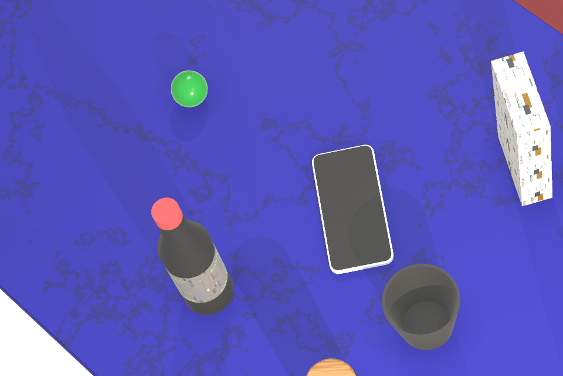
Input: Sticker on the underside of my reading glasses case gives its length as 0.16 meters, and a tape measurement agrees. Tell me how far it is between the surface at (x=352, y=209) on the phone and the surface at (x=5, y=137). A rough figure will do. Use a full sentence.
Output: A straight line from the surface at (x=352, y=209) on the phone to the surface at (x=5, y=137) would be 0.5 meters long.
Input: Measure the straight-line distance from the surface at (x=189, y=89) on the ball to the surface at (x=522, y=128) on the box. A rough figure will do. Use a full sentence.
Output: The distance from the surface at (x=189, y=89) on the ball to the surface at (x=522, y=128) on the box is 0.5 meters.
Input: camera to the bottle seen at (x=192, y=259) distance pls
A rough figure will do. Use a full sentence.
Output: The bottle seen at (x=192, y=259) sits 1.8 meters from the camera.
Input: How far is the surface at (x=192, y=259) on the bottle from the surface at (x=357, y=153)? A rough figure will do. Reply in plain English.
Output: Straight-line distance, the surface at (x=192, y=259) on the bottle to the surface at (x=357, y=153): 0.3 meters.
